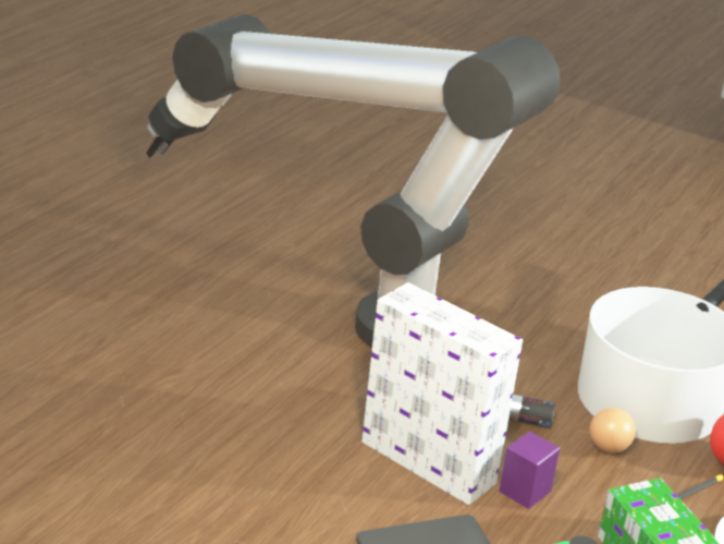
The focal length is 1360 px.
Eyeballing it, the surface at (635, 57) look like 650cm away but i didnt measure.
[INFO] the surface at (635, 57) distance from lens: 295cm
